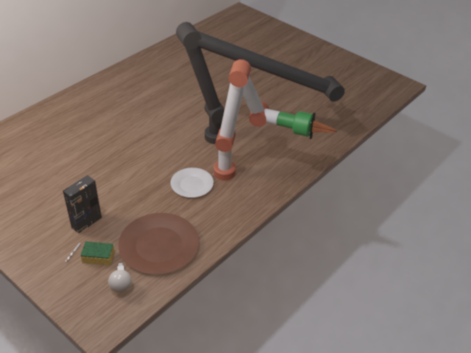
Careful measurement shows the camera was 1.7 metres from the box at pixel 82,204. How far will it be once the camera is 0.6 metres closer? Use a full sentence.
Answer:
That would be 1.1 metres.
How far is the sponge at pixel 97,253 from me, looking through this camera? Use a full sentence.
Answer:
The sponge at pixel 97,253 has a depth from the camera of 1.7 metres.
